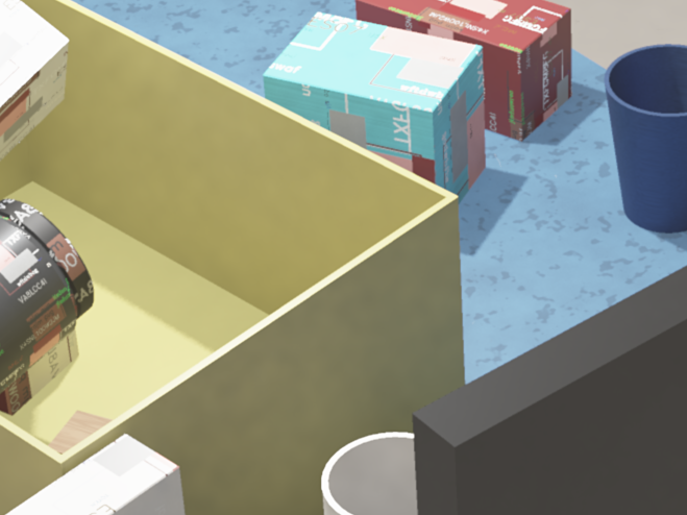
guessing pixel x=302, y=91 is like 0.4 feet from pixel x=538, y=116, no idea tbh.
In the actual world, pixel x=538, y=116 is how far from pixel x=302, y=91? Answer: 0.6 feet
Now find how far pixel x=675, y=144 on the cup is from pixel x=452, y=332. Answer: 0.8 feet
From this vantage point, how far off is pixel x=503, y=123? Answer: 6.3 feet
